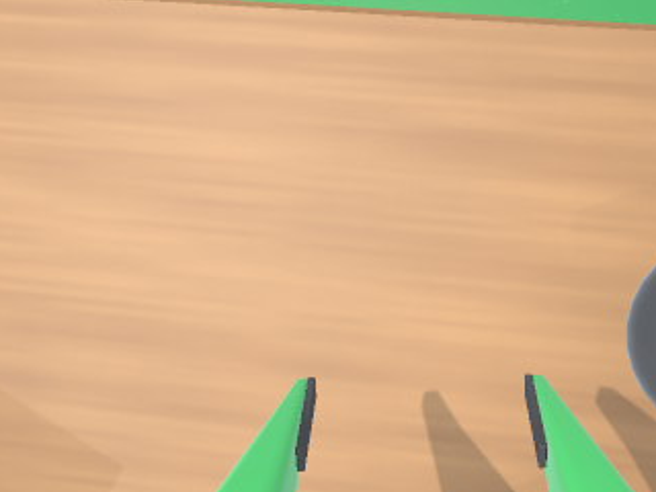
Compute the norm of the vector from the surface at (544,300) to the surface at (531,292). Roughly 0.3 cm.
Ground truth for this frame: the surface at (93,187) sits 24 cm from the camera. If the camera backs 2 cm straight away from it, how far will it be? That comes to 26 cm.
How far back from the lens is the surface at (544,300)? The camera is 21.7 cm from the surface at (544,300).
